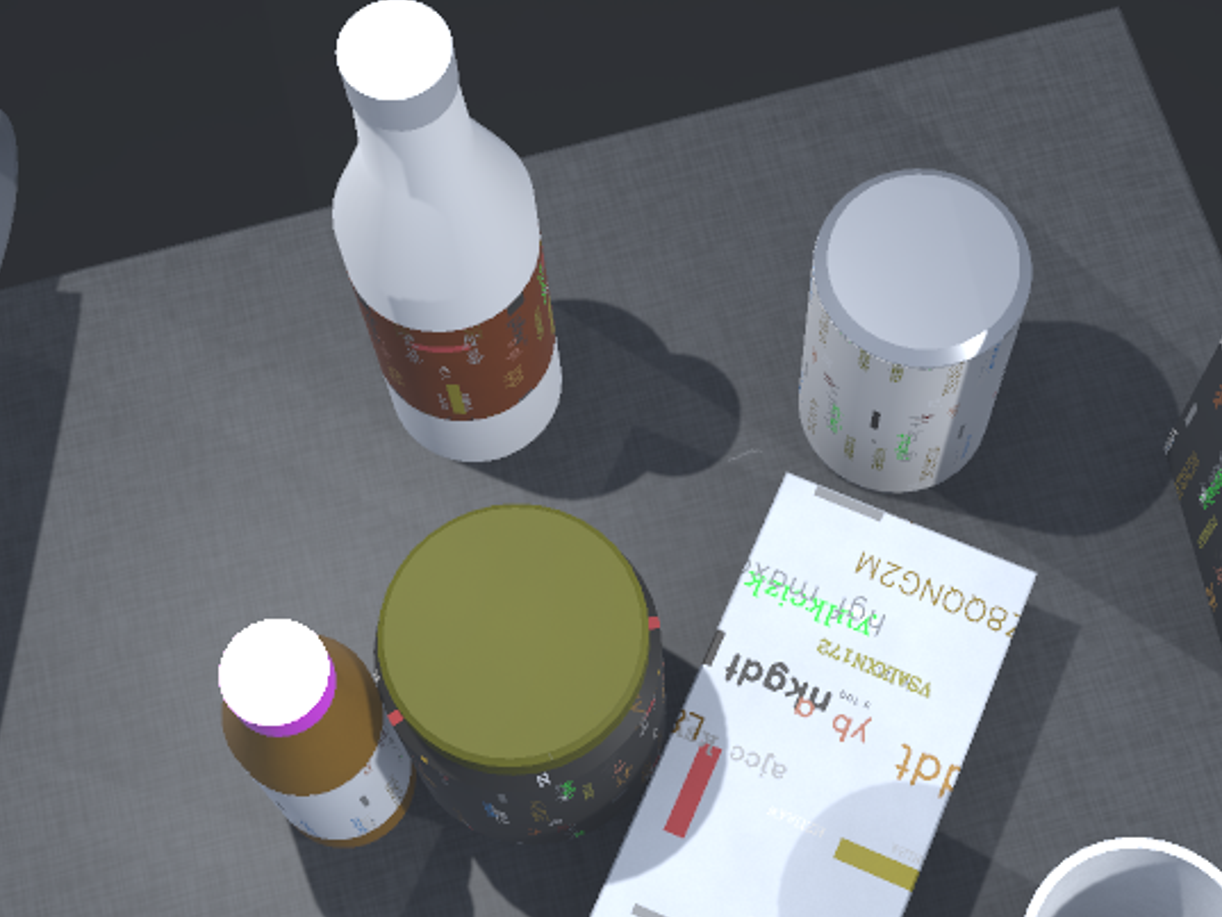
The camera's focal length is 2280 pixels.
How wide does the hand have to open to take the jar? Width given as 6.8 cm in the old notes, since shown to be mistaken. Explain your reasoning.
Depth ≈ 66.4 cm
Edge pixels: (398, 736), (654, 608)
Span in pixels = √((654 − 398)² + (736 − 608)²) = 286 px
True span = depth × span in pixels ÷ focal length = 66.4 × 286 ÷ 2280 = 8.3 cm
